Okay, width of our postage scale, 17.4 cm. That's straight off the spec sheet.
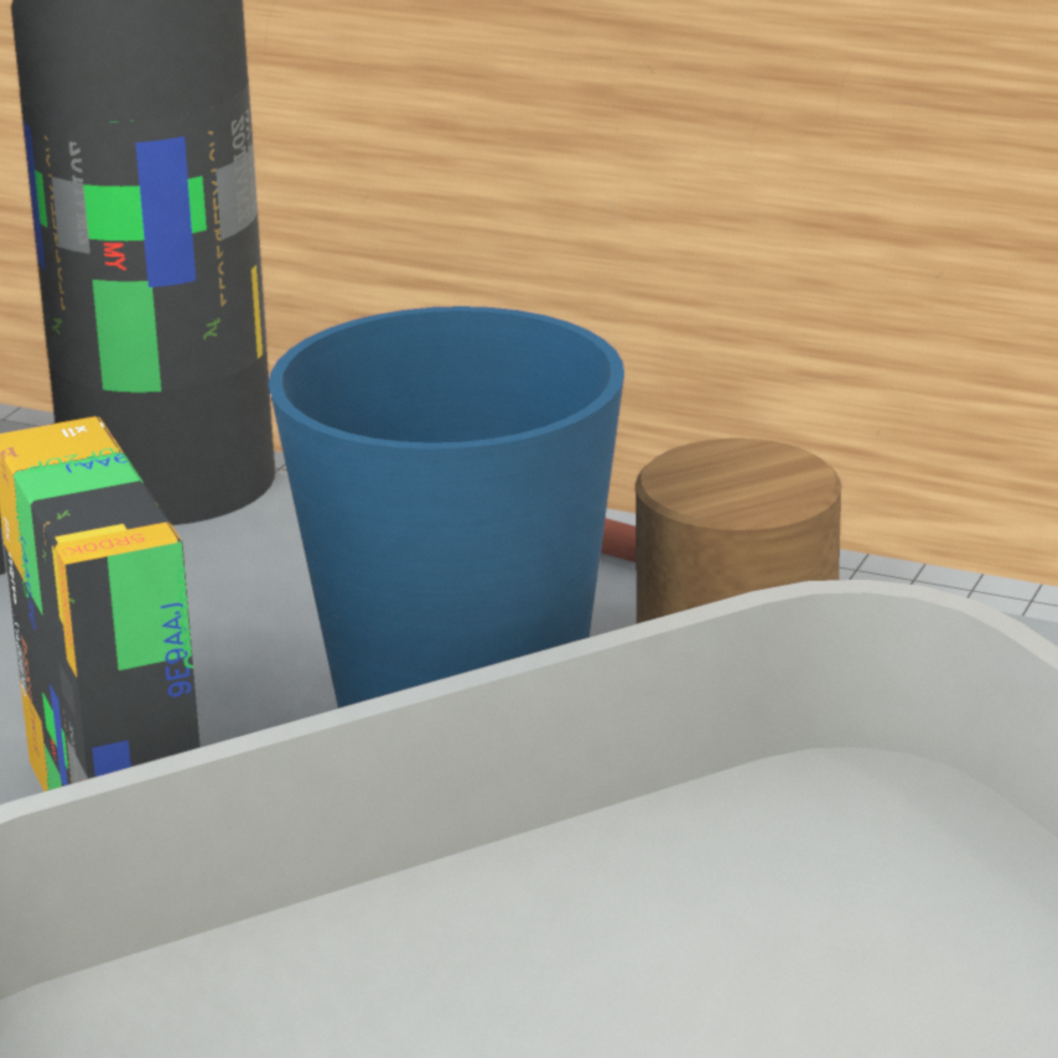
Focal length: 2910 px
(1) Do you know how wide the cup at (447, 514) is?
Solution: About 7.1 cm
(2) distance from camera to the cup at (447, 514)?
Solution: About 62.5 cm
